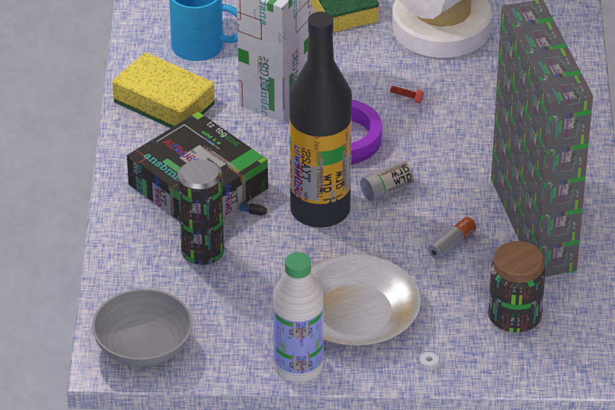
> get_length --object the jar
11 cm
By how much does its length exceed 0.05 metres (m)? 0.06
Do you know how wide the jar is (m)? 0.06
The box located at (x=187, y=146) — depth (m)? 3.31
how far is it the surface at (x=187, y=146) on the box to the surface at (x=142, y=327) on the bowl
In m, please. 0.28
